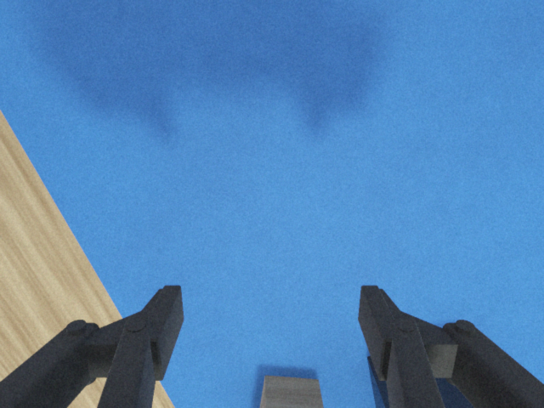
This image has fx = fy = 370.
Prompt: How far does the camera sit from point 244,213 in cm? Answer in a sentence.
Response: Point 244,213 sits 19.7 centimetres from the camera.

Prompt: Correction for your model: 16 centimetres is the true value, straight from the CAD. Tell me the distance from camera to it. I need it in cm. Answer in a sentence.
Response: The depth of point 244,213 is 16 centimetres.

